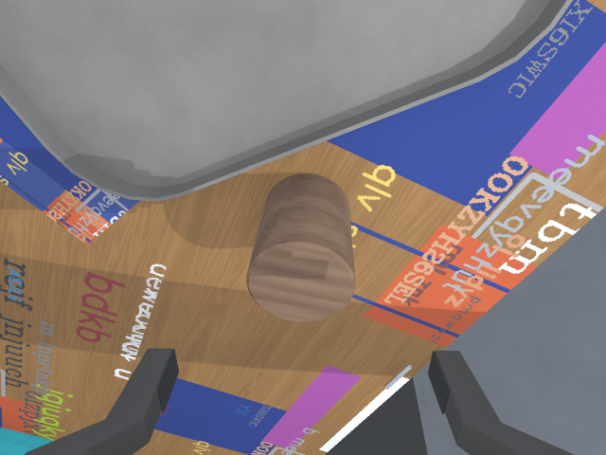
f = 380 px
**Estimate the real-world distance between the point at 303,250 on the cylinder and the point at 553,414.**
approx. 47.4 cm

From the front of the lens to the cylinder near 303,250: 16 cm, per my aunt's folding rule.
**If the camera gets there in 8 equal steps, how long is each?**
2 cm

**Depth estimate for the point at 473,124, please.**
approx. 18.9 cm

